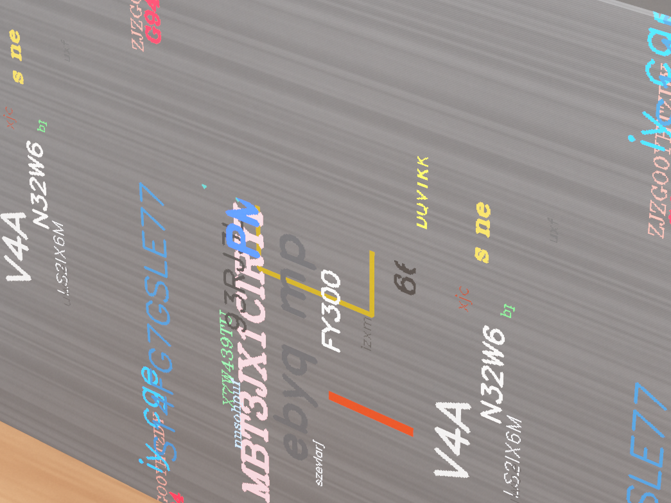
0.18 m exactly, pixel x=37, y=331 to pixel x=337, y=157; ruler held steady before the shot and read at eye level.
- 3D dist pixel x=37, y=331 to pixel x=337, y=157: 0.18 m
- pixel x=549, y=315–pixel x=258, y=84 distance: 0.12 m
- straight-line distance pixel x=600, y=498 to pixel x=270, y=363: 0.13 m
